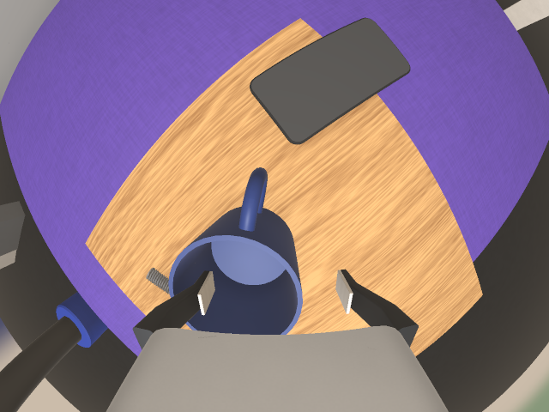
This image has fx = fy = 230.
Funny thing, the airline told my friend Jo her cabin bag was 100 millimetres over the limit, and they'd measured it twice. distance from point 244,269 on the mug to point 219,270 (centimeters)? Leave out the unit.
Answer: 2.6
